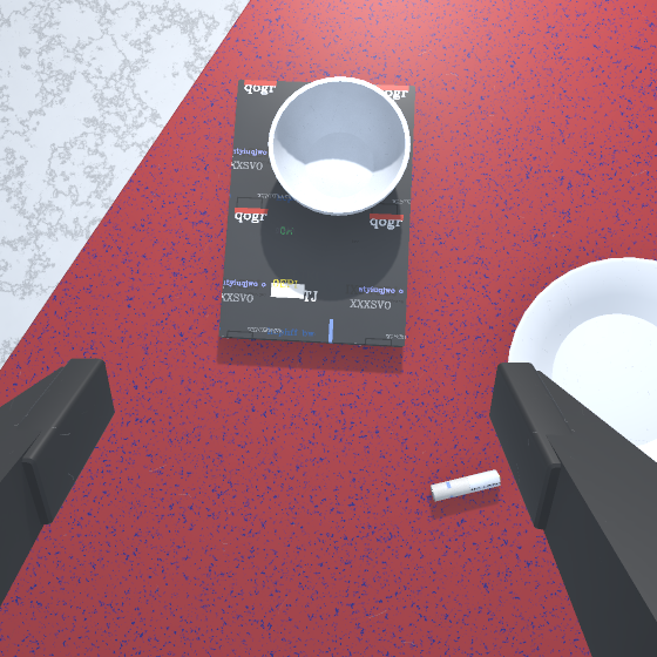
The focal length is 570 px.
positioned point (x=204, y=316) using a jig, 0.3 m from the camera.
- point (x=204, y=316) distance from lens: 0.3 m.
